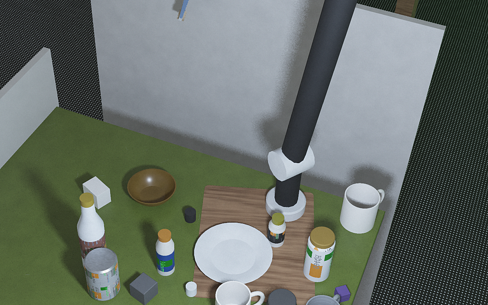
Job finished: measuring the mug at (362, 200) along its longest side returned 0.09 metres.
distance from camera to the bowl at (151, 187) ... 1.46 metres.
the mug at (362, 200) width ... 0.06 metres.
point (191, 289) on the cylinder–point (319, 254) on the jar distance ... 0.22 metres.
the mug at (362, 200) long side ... 0.09 metres.
